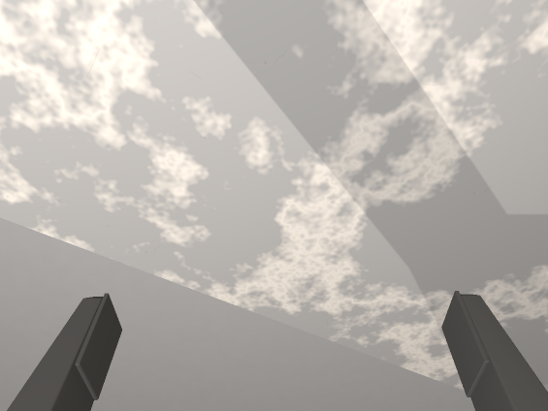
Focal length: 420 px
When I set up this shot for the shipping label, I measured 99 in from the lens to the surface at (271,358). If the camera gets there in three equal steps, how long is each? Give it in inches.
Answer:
33 in
